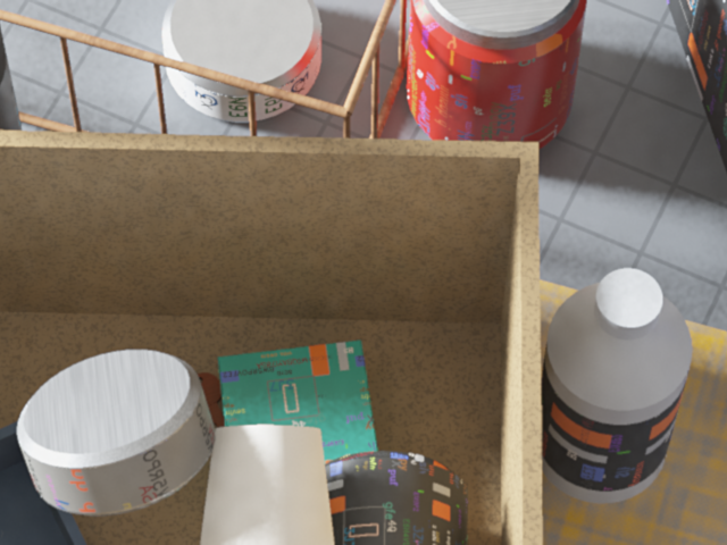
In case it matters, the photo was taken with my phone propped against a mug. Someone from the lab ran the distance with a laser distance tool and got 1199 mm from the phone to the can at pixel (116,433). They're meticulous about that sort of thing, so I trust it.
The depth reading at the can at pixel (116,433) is 1199 mm.
